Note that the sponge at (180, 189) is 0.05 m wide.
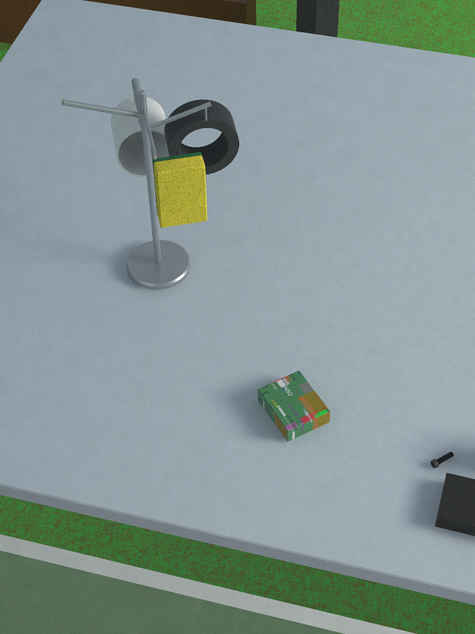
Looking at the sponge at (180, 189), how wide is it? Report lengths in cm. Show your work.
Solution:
Actual size = 5.0 cm (given)
So the width is 5.0 cm.
